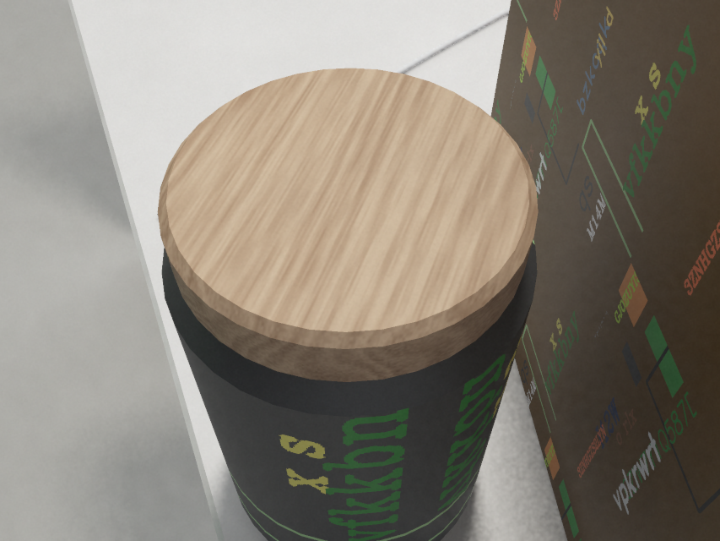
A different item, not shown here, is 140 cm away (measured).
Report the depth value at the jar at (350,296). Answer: Around 12 cm.
